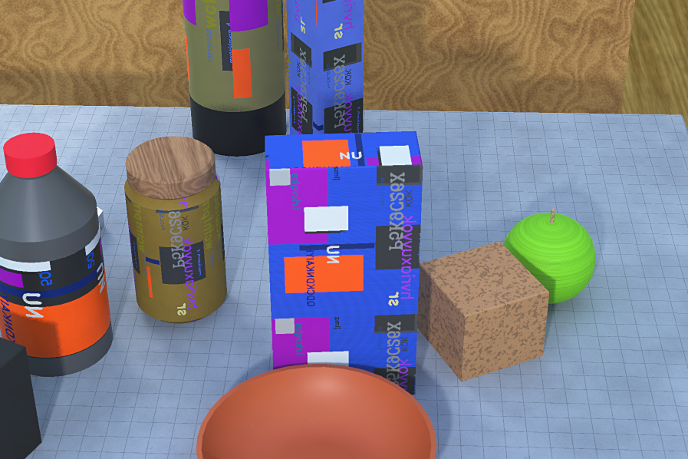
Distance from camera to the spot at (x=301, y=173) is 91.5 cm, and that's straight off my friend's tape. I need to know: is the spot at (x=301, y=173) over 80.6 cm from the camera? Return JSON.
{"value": true}
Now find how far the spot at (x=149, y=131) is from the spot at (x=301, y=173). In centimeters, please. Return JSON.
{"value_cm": 46.8}
